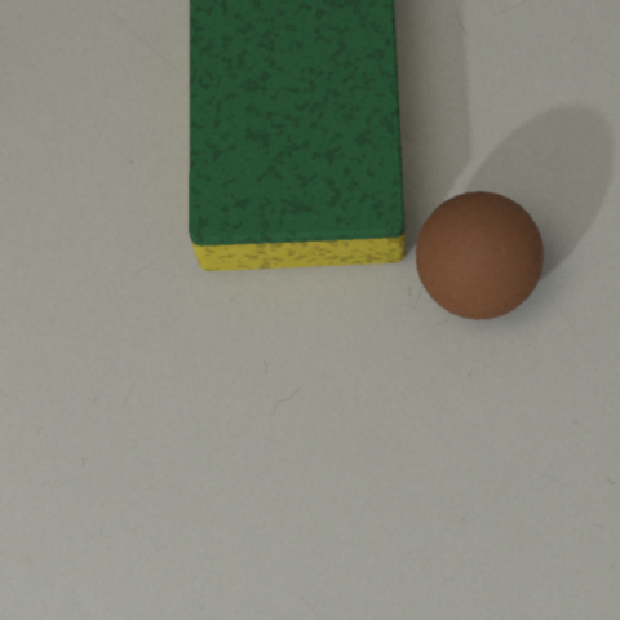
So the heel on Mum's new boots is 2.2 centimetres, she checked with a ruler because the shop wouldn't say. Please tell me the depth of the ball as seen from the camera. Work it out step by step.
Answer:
Real size ~ 3.8 cm
Opposite edges: (416, 255), (543, 255)
Size in pixels = 543 - 416 = 127 px
Focal length ~ 1630 px
Depth = focal length * real size / size in pixels = 1630 * 3.8 / 127 = 48.8 cm
